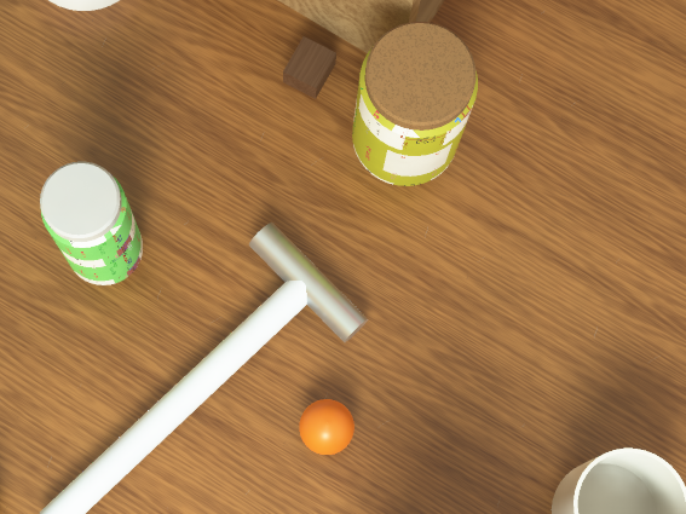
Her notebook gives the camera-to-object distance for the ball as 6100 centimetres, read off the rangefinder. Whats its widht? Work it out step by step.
6100 centimetres can't be right, so I'll go by the picture.
Depth ≈ 111.7 cm
Opposite edges: (299, 426), (353, 426)
Size in pixels = 353 - 299 = 54 px
Focal length ≈ 1460 px
Real size = depth · size in pixels / focal length = 111.7 · 54 / 1460 = 4.1 cm
